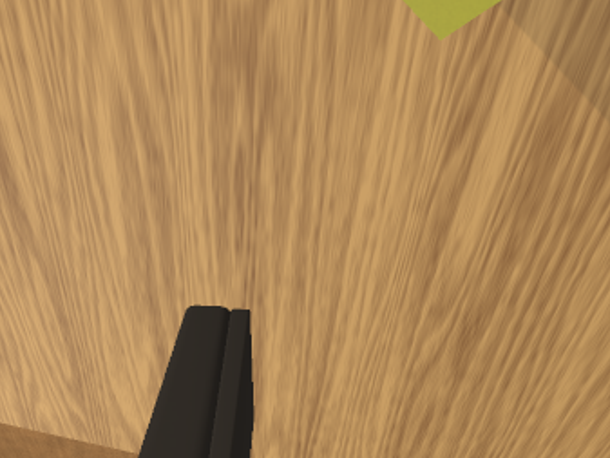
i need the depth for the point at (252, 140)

8.9 in

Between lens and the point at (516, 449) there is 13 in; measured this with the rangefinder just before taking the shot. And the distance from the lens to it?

13 in

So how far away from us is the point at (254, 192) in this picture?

9.8 in

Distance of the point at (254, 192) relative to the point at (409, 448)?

6 in

